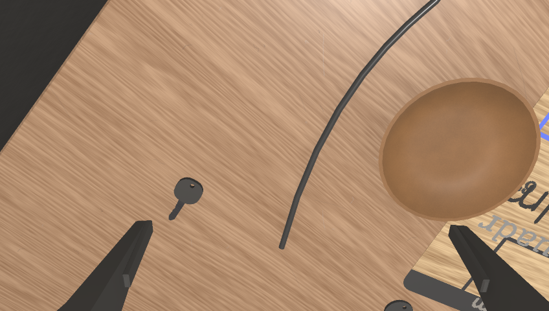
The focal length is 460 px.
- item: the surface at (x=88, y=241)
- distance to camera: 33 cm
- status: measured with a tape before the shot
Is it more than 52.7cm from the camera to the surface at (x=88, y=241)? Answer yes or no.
No
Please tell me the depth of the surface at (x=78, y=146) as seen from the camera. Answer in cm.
29.8cm
